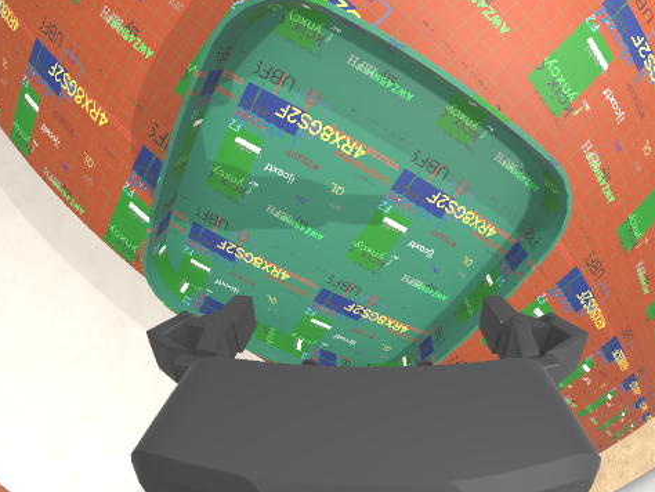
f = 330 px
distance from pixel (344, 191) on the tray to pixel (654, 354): 25 inches
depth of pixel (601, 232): 10 inches
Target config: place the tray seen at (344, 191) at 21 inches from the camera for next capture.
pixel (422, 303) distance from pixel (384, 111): 7 inches
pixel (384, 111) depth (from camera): 8 inches
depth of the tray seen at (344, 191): 10 inches
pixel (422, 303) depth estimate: 12 inches
